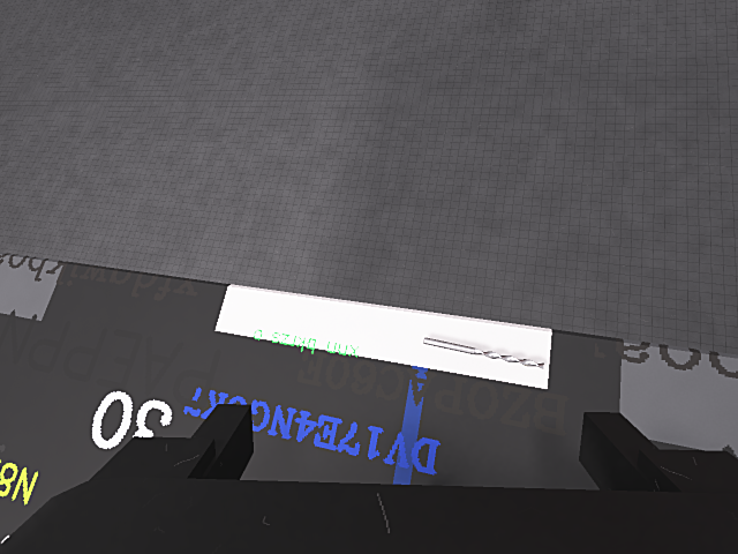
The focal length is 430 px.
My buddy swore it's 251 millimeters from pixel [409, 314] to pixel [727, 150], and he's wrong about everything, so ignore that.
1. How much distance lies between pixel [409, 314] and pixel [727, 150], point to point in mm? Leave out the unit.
1216
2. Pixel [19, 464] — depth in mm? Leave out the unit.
243
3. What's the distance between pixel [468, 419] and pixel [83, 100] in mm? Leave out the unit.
2001
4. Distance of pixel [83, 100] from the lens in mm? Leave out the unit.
1655
